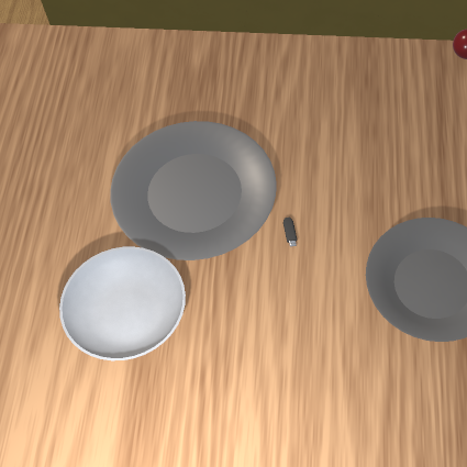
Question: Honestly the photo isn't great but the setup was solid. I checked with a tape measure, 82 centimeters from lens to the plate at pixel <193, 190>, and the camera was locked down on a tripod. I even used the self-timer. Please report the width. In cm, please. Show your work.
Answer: Depth ≈ 82.0 cm (given)
Edge pixels: (112, 210), (273, 170)
Apparent size = √((273 − 112)² + (210 − 170)²) = 166 px
Focal length ≈ 770 px
Actual size = depth × apparent size / focal length = 82.0 × 166 / 770 = 17.7 cm
